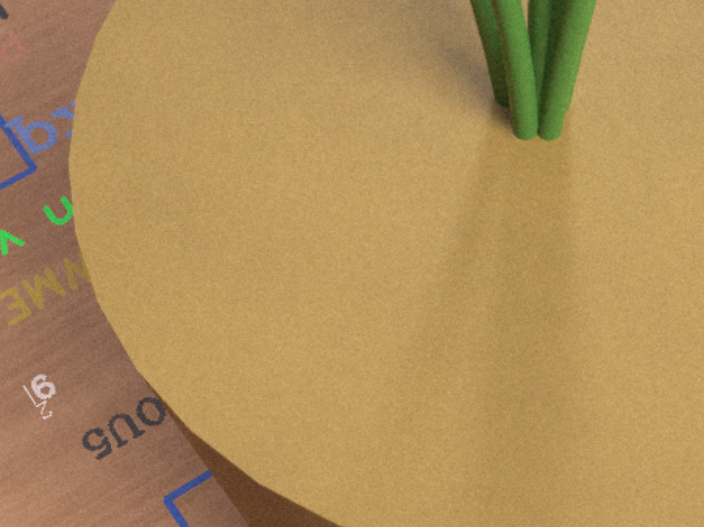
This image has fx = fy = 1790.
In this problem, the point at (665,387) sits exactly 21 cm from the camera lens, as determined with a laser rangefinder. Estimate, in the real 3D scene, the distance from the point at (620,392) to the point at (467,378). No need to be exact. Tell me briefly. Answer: Straight line: 2 cm.
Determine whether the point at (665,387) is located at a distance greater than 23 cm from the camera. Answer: no
